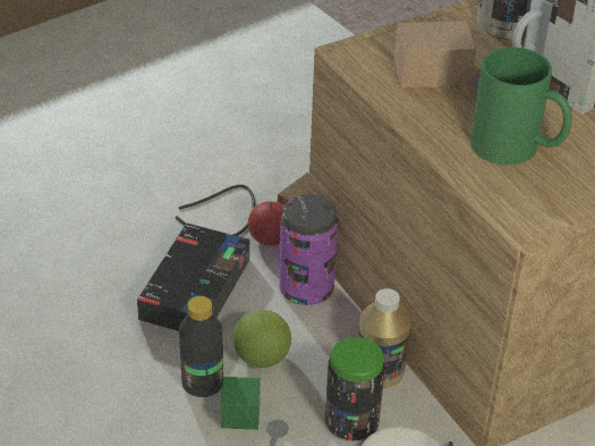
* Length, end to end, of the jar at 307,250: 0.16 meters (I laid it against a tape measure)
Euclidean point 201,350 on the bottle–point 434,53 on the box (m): 0.48
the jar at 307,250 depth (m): 1.78
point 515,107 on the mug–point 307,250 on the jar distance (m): 0.4
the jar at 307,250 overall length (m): 0.16
